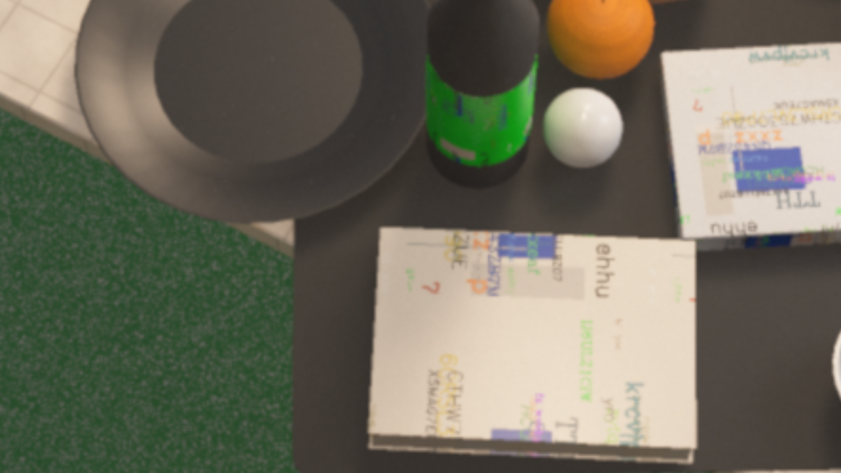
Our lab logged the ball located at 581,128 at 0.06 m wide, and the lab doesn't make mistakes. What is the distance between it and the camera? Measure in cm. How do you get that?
Physical size: about 6.0 cm (as stated)
Opposite edges: (543, 128), (621, 128)
Apparent size = 621 - 543 = 78 px
Focal length: about 2820 px
Depth = focal length * physical size / apparent size = 2820 * 6.0 / 78 = 216.9 cm
